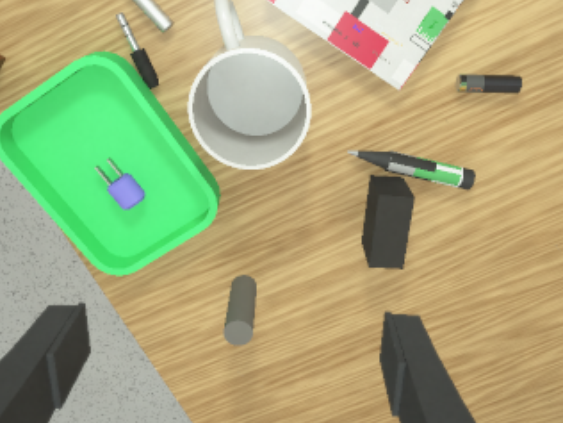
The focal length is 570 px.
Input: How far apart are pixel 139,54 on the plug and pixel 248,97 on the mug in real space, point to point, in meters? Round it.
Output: 0.09
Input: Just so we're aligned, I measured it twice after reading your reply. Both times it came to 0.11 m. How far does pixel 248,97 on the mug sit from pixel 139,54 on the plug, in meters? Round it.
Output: 0.11
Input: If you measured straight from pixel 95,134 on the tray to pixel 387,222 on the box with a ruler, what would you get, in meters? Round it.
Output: 0.31
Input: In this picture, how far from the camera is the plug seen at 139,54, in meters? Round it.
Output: 0.54
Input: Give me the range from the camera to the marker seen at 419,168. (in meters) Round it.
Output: 0.58
